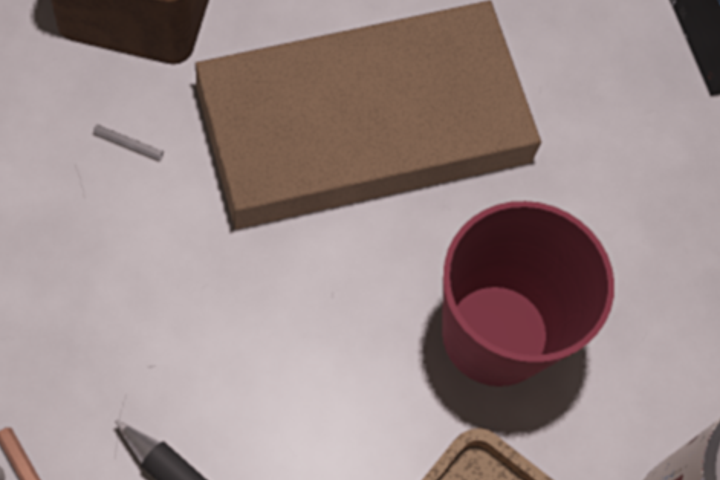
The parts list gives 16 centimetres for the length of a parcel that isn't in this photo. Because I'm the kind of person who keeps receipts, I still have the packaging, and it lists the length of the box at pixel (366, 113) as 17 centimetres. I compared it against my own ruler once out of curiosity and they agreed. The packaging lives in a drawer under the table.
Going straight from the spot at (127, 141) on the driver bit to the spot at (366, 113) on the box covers 13 centimetres.
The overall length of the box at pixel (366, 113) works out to 17 centimetres.
